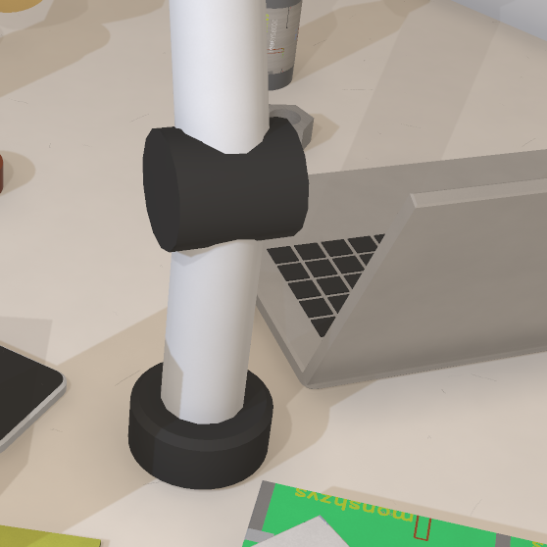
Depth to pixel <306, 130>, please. 98.3 cm
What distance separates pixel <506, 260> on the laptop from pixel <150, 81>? 45.1 cm
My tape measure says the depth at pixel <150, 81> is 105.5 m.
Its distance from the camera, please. About 105.5 cm, going by the photo. Is 105.5 m a typo?
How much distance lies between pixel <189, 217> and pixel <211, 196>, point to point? 1.3 cm
